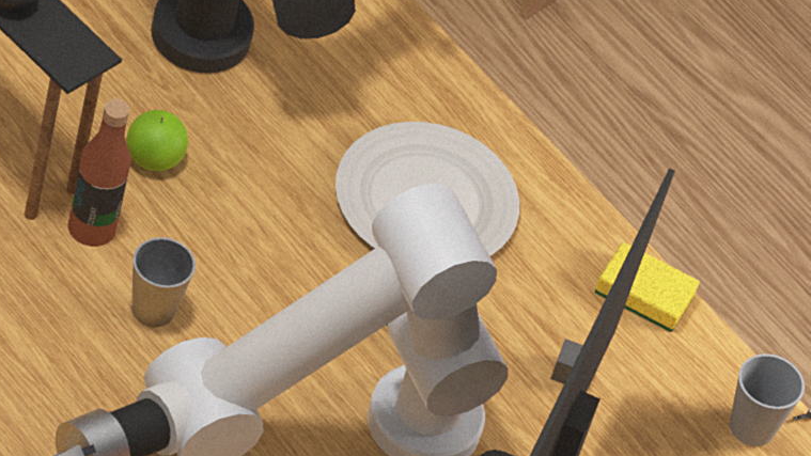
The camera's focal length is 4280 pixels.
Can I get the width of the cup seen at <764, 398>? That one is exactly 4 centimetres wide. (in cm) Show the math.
Actual size ≈ 4.0 cm, as given
No estimate is needed, so the answer is 4.0 cm.
